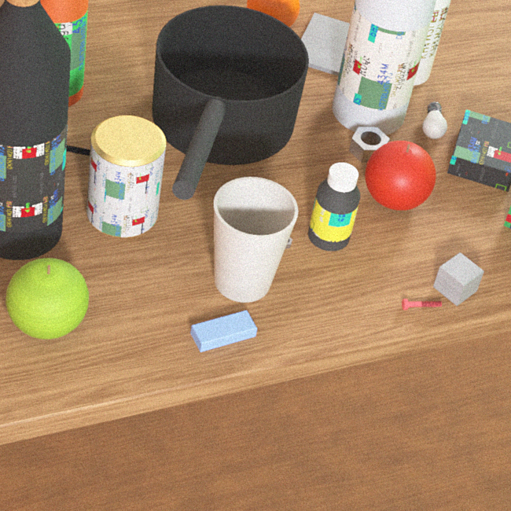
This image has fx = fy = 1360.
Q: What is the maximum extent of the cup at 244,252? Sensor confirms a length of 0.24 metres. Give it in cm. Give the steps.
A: Real span ≈ 24.0 cm, as given
Answer: 24.0 cm
